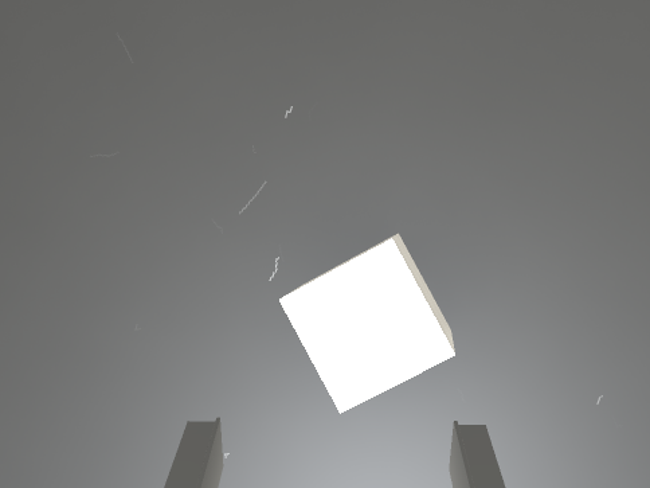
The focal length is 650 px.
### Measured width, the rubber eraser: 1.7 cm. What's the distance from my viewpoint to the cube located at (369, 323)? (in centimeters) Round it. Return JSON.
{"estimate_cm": 21}

